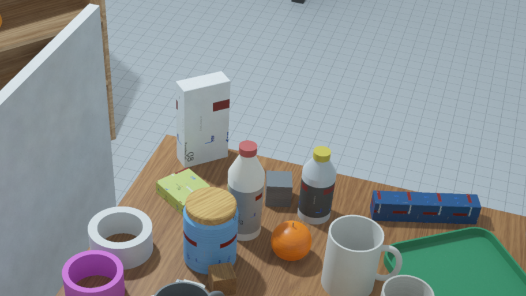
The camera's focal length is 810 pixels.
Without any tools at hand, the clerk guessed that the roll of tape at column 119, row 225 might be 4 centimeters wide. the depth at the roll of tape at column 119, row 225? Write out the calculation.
Physical span ≈ 10.3 cm
Opposite edges: (88, 239), (152, 236)
Span in pixels = √((152 − 88)² + (239 − 236)²) = 64 px
Distance = focal length × physical span ÷ span in pixels = 810 × 10.3 ÷ 64 = 130.4 cm
